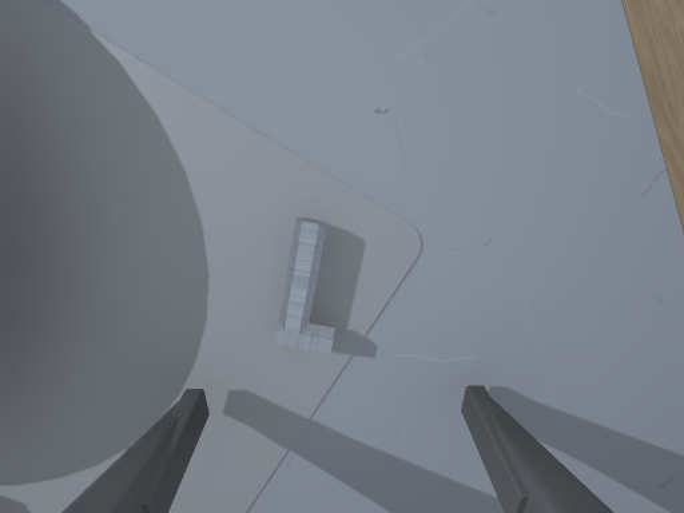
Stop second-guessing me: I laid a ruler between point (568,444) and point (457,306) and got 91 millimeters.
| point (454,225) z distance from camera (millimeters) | 122 |
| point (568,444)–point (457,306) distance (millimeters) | 91 |
